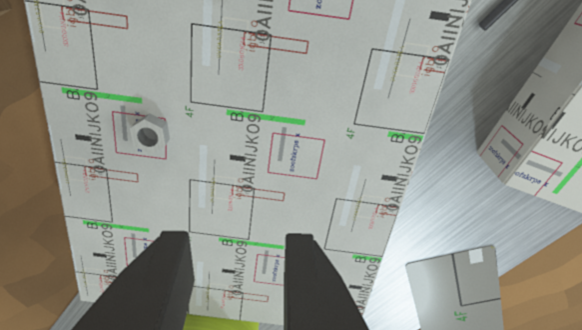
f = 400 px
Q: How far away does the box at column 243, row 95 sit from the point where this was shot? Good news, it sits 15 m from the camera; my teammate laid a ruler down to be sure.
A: Roughly 15.2 centimetres. The 15 m figure must have the wrong number or unit.
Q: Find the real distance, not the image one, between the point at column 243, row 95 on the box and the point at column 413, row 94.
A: 6.4 centimetres
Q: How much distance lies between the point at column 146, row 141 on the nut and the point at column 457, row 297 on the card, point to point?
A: 22 centimetres
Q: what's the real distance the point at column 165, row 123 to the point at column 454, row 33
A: 11.1 centimetres
